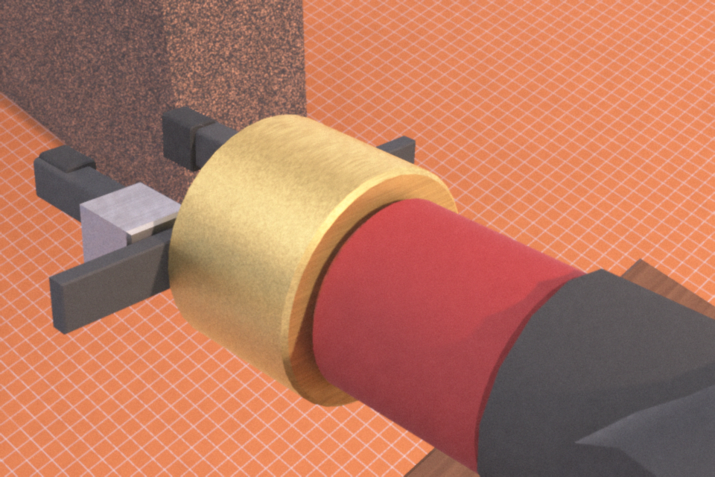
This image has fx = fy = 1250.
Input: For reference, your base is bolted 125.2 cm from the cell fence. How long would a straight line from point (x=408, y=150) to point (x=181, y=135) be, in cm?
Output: Looks like 7.4 cm.
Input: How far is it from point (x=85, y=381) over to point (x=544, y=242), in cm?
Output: Estimated: 63.4 cm.
